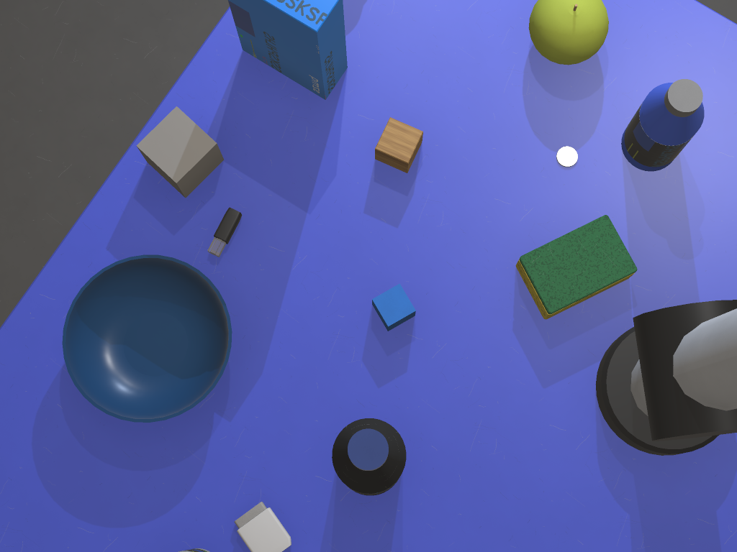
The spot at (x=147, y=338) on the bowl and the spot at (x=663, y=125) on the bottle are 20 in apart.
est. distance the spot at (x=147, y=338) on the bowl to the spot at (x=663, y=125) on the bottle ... 20 in
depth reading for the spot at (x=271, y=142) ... 45 in
